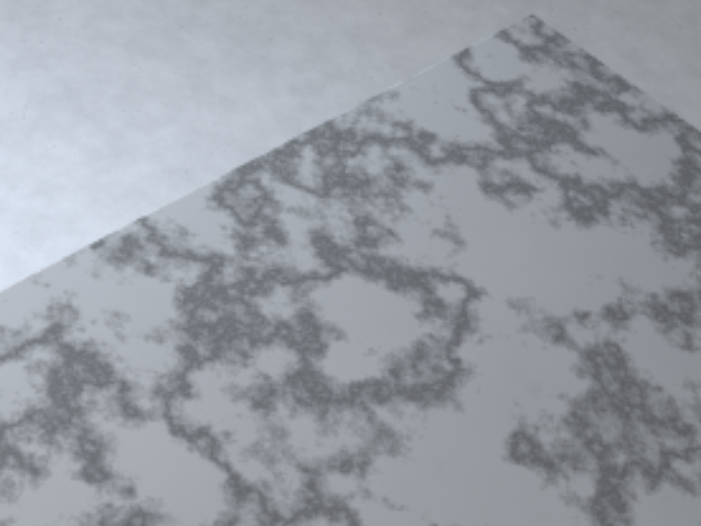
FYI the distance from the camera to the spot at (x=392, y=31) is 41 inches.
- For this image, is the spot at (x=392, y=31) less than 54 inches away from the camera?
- Yep.
